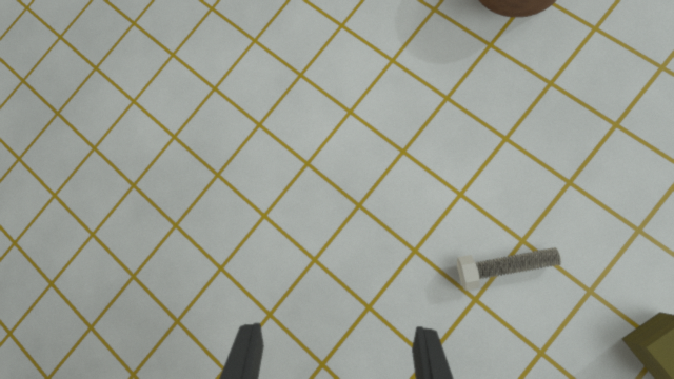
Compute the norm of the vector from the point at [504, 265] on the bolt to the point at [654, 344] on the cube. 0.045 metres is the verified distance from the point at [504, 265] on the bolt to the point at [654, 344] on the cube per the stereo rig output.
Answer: 0.045 metres
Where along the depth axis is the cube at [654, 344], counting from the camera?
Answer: around 0.123 metres
